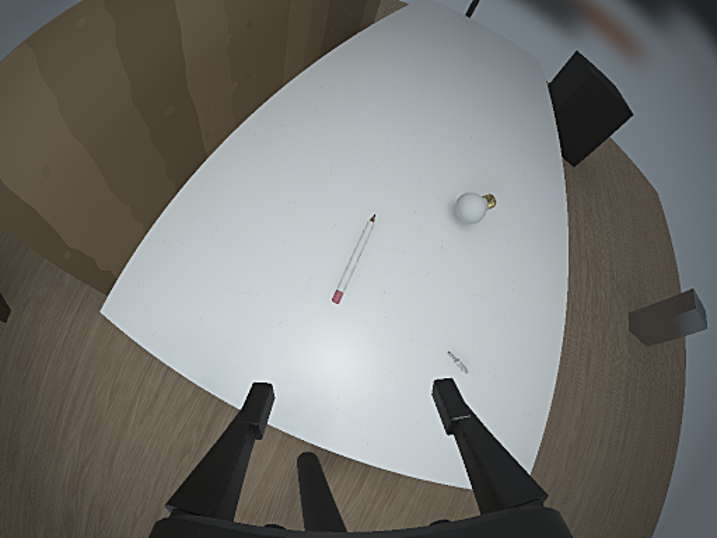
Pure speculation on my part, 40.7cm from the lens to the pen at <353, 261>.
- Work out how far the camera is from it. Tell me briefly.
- Depth: 38.9cm.
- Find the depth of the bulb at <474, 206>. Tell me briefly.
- Somewhere near 42.8cm.
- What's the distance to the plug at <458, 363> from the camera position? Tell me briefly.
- Close to 37.5cm.
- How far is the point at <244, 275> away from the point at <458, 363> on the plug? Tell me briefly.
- It comes to 31.4cm.
